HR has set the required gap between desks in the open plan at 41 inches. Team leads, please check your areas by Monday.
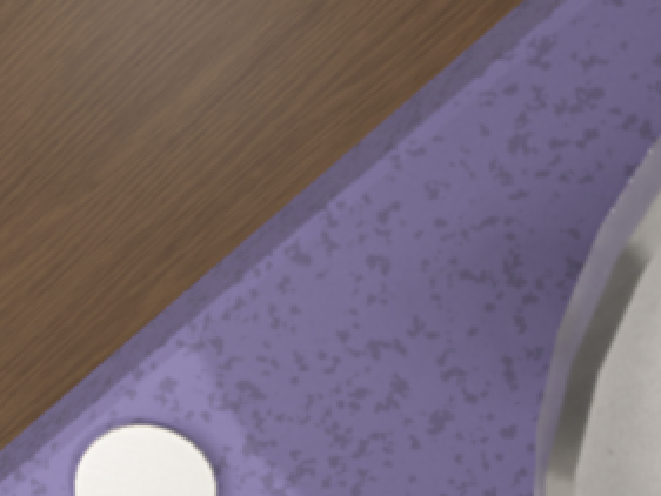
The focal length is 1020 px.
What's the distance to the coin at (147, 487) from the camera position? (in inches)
6.5 inches
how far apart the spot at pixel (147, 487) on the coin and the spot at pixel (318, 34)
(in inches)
37 inches
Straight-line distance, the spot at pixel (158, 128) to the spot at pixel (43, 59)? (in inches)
5.6 inches
